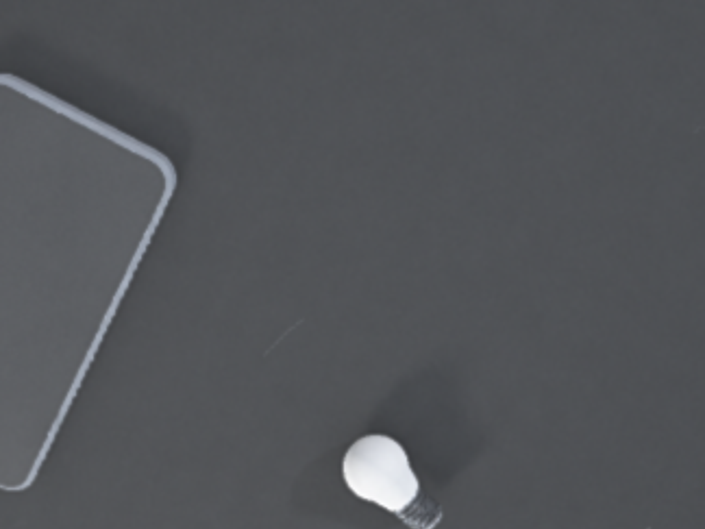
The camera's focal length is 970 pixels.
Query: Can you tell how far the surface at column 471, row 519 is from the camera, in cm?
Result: Maybe 36.1 cm.
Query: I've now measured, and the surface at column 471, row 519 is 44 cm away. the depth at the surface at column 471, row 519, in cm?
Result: Based on your figure, 44 cm.
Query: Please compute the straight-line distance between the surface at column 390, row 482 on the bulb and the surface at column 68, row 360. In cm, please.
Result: Straight line: 14.7 cm.
